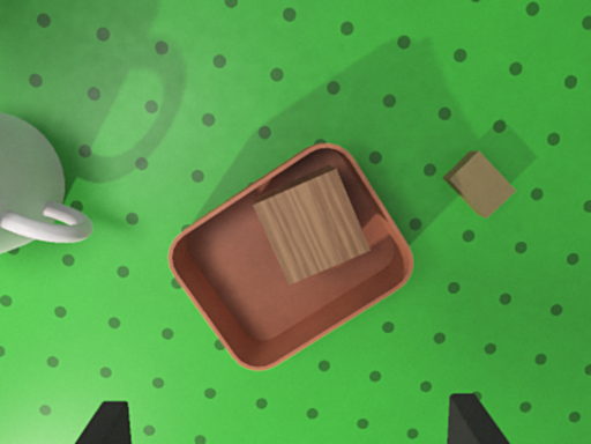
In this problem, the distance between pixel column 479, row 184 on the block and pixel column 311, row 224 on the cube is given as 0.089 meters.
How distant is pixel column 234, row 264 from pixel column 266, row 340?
0.044 meters.
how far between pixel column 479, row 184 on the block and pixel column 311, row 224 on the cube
0.089 meters.
